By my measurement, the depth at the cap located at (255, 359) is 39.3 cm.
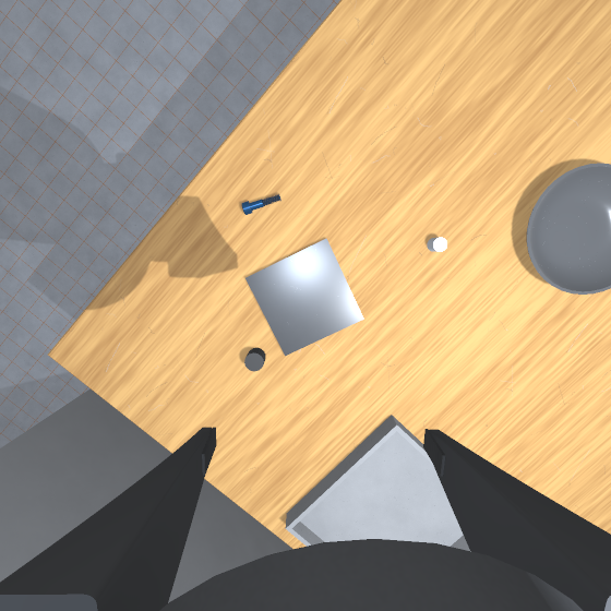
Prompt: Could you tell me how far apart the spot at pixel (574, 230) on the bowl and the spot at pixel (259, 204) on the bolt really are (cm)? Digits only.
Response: 35

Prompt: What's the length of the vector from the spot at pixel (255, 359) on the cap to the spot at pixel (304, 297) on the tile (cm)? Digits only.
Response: 8.9

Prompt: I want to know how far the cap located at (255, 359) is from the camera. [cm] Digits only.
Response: 39.3

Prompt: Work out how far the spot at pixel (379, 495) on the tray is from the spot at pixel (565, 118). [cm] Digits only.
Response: 48.3

